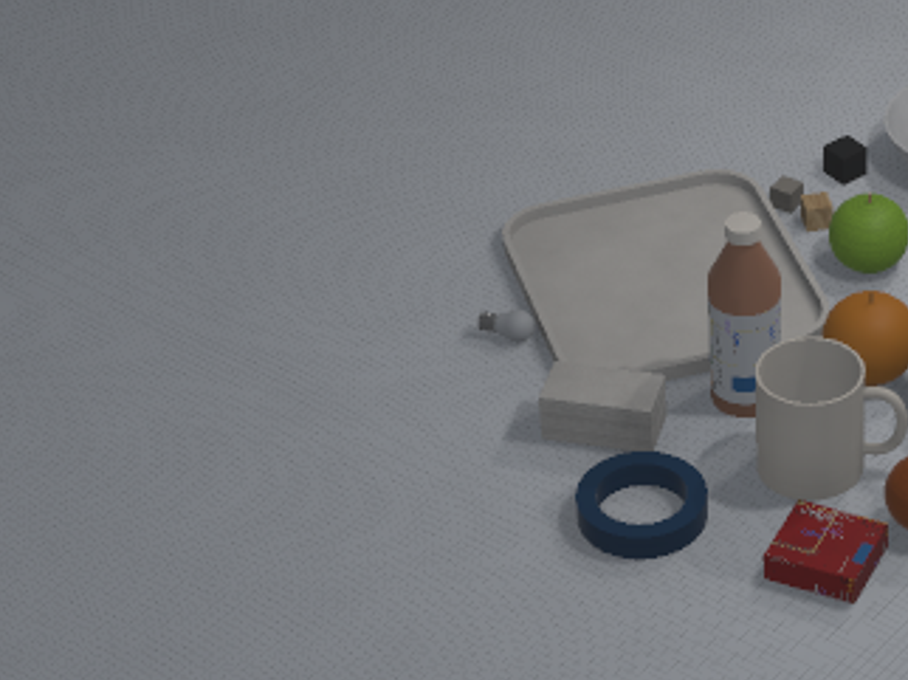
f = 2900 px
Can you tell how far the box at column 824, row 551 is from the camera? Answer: 2.33 m
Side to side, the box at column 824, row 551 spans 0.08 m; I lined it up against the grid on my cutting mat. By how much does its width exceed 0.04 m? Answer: 0.04 m
